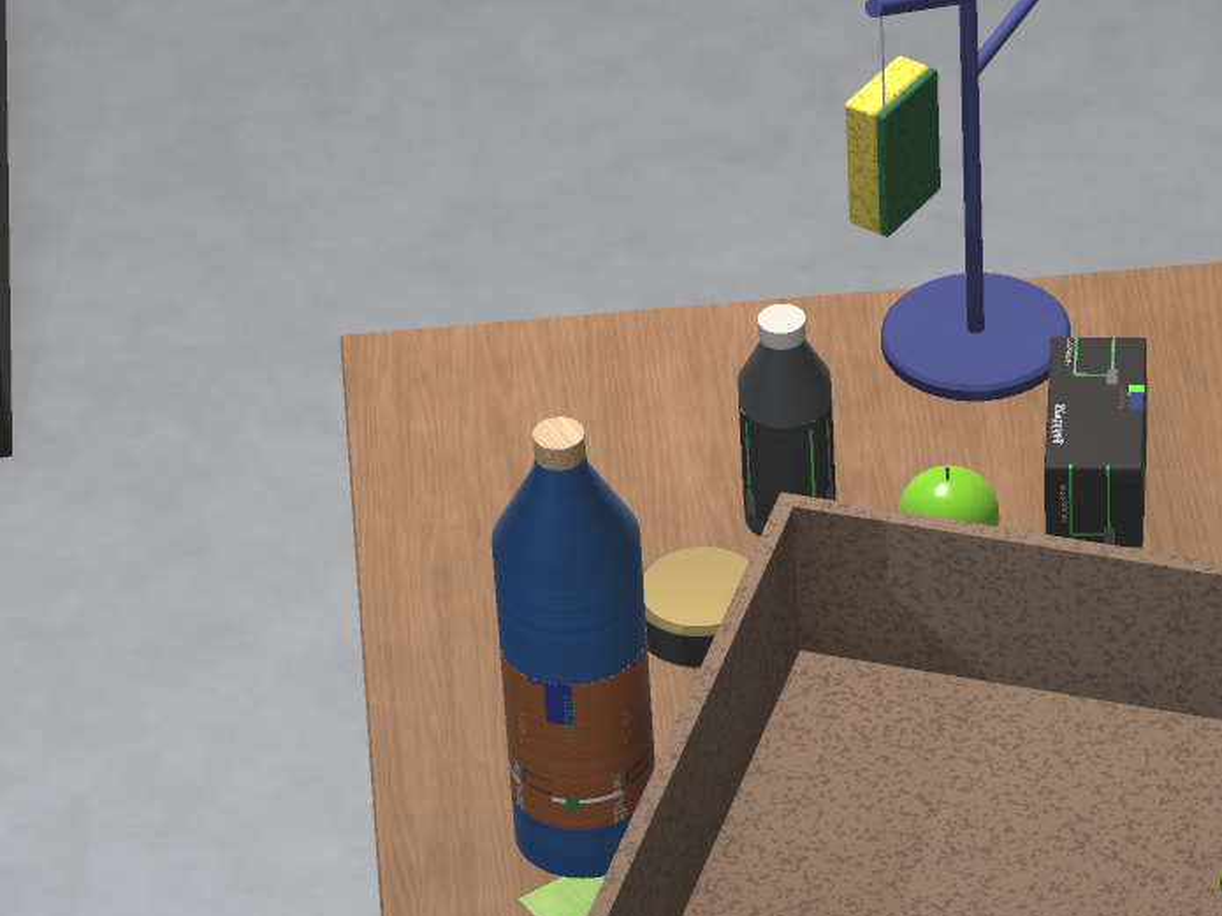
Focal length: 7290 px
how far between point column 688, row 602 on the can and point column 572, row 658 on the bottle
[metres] 0.26
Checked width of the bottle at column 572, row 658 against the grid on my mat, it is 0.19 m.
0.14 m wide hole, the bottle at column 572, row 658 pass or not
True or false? False
